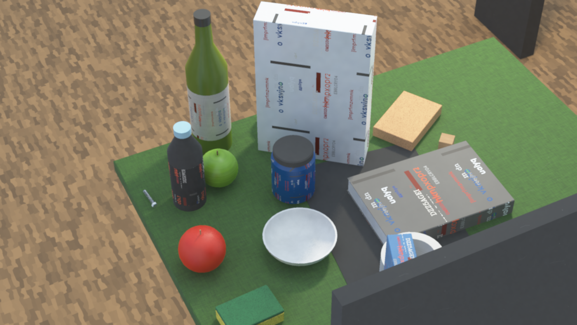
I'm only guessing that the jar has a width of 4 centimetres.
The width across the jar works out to 8 centimetres.
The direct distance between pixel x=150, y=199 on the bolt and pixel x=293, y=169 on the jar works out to 27 centimetres.
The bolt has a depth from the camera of 181 centimetres.
